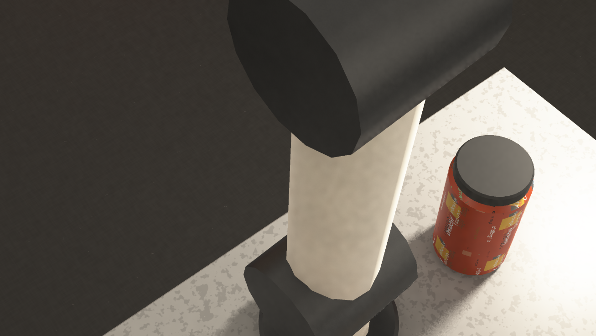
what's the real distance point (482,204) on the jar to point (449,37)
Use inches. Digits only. 14.5
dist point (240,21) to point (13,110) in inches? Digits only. 70.6
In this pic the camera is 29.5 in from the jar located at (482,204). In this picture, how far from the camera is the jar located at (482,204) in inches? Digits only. 29.5
